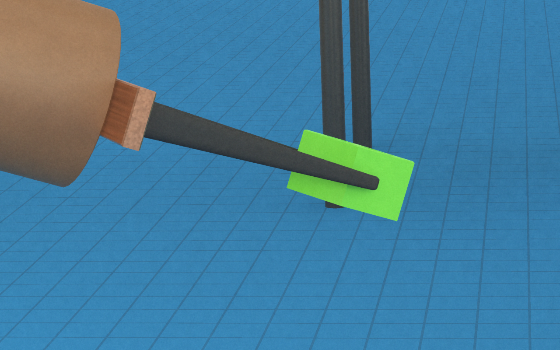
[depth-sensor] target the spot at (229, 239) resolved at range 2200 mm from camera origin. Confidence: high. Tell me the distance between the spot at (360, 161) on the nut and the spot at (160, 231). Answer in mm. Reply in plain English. Straight line: 1643 mm.
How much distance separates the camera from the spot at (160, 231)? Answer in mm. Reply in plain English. The depth is 2256 mm.
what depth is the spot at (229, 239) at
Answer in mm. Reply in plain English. 2200 mm, as you mentioned.
